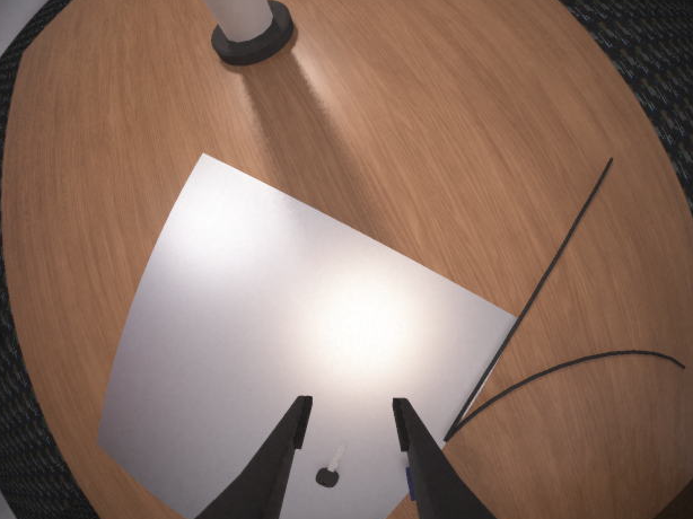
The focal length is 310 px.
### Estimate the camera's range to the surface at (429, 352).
237 mm

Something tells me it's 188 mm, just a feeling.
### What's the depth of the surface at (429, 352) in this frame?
237 mm

